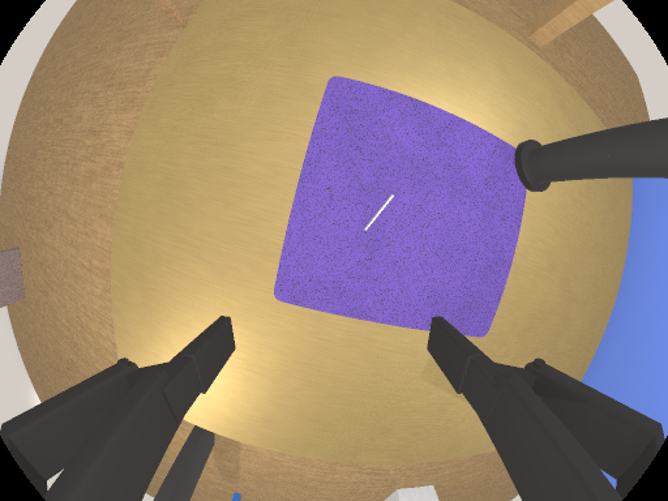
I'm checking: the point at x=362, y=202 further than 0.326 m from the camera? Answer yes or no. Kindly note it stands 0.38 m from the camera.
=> yes
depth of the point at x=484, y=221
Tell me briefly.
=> Depth: 0.39 m.
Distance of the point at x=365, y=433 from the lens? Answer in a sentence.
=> It's 0.454 m away.
